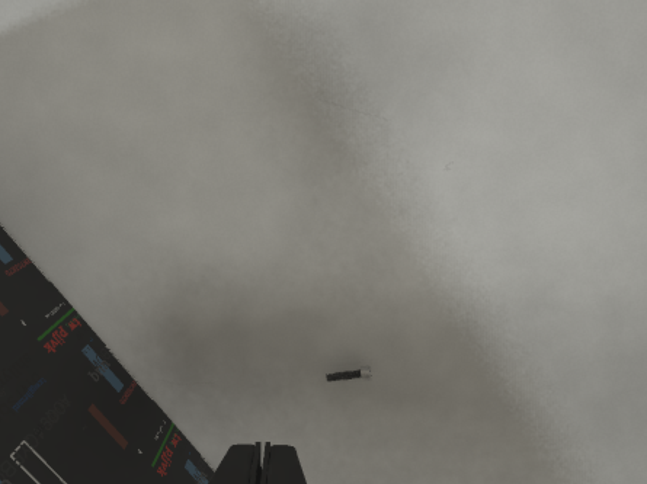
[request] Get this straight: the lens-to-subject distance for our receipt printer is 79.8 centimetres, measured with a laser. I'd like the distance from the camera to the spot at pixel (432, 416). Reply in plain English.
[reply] Looks like 23.1 centimetres.
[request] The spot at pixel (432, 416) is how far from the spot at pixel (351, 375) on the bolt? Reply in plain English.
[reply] It's about 4.3 centimetres.
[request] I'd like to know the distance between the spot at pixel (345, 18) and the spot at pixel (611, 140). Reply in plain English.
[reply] Looks like 10.4 centimetres.
